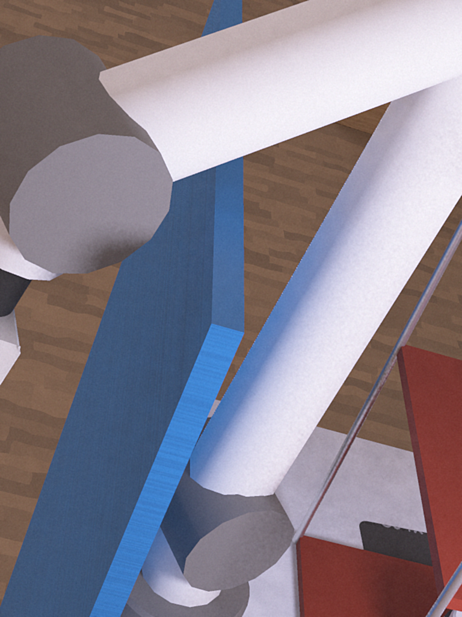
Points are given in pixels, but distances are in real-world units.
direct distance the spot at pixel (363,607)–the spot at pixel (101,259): 59.3 cm
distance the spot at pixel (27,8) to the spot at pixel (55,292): 137.9 cm
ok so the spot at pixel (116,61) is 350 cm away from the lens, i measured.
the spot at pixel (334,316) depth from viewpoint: 90 cm
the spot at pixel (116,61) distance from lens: 350 cm
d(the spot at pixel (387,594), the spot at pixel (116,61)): 254.2 cm
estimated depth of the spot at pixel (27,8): 357.6 cm
